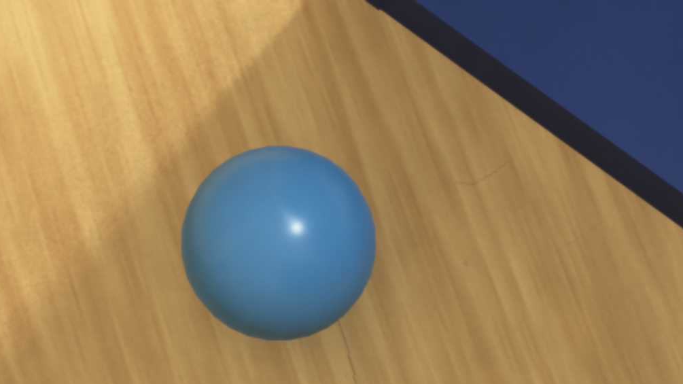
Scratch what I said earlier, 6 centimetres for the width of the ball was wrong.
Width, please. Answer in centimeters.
4.2 centimeters.
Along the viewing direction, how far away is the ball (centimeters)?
57.5 centimeters.
